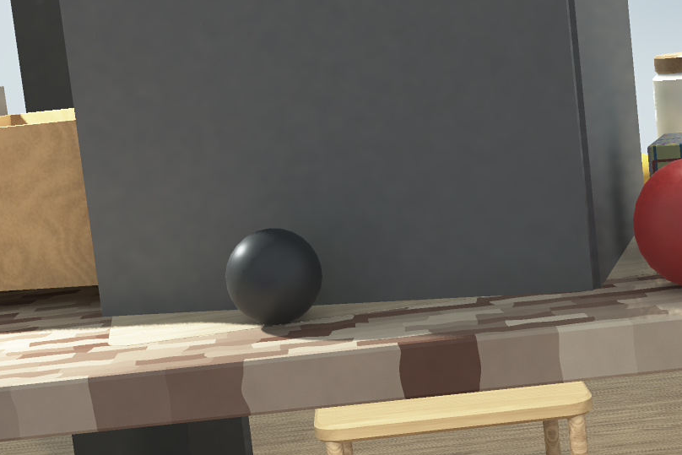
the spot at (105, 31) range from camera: 90.9 centimetres.
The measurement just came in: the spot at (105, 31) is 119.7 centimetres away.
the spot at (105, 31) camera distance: 119.7 centimetres.
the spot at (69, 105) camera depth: 462.3 centimetres.
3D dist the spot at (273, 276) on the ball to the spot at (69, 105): 366.3 centimetres.
